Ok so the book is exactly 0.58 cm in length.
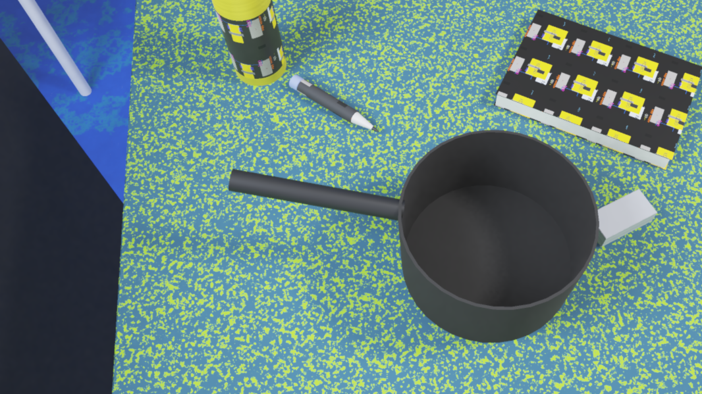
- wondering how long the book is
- 0.58 cm can't be right. It looks like about 22.6 cm.
